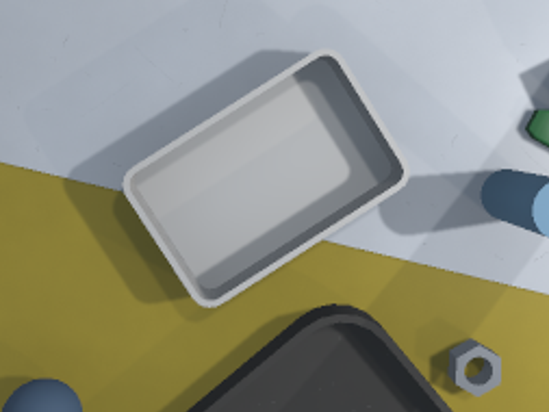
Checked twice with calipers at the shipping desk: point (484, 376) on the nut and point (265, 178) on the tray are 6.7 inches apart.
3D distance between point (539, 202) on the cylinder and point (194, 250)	7.2 inches
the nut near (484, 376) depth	17.1 inches
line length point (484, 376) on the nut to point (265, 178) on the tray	6.7 inches
